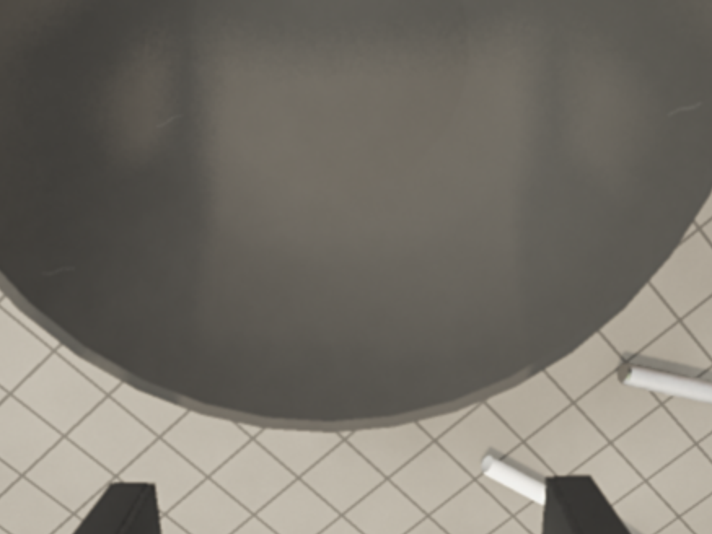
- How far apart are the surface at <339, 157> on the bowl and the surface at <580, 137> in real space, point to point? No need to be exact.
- About 6 centimetres
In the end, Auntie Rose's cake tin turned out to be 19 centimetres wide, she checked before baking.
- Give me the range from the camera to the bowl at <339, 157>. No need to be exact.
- About 15 centimetres
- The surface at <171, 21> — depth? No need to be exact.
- About 14 centimetres
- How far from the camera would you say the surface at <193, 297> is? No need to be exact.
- About 14 centimetres
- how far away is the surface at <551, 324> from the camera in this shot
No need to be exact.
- About 13 centimetres
